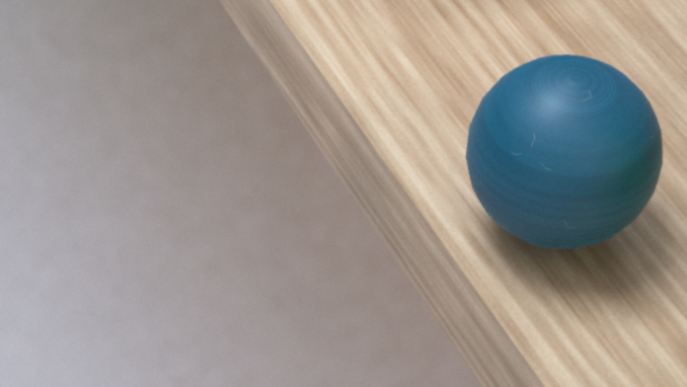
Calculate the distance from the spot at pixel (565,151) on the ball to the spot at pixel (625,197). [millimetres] 18 millimetres
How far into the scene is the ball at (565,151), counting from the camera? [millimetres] 351 millimetres
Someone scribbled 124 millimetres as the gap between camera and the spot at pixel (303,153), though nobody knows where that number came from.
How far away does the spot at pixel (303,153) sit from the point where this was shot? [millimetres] 1291 millimetres
